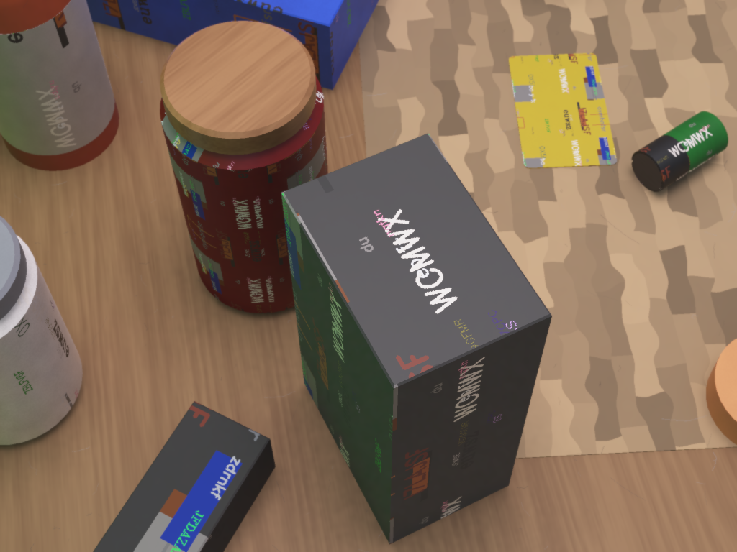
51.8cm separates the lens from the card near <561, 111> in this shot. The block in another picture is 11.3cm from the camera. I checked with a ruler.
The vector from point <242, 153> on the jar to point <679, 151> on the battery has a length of 20cm.
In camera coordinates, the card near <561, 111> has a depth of 51.8cm.
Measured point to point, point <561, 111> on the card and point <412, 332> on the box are 23.2cm apart.
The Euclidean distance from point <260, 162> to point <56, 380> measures 11.4cm.
